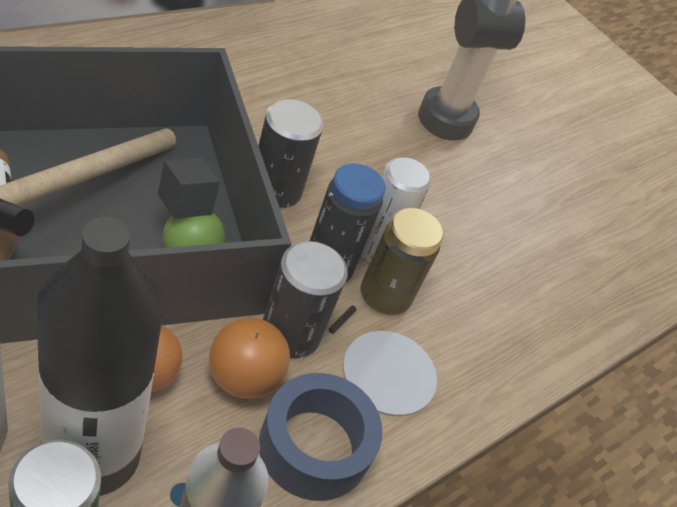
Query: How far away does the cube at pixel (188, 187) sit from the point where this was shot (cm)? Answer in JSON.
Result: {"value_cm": 87.3}
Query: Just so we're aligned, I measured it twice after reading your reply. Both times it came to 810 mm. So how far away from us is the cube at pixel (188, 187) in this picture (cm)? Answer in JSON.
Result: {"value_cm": 81}
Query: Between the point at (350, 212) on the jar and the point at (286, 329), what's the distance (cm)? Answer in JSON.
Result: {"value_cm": 12.7}
